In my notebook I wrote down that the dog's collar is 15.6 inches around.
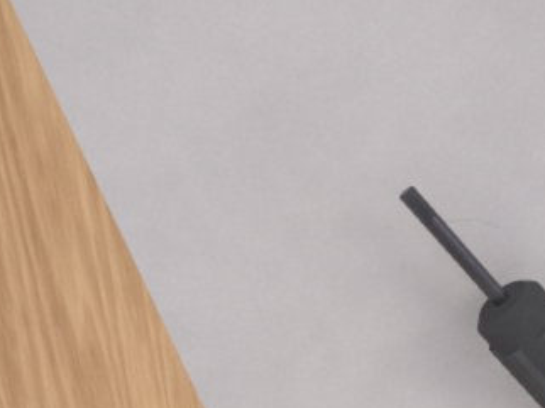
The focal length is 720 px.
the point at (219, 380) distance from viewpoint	8.9 inches.
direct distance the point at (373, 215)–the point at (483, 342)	2 inches.
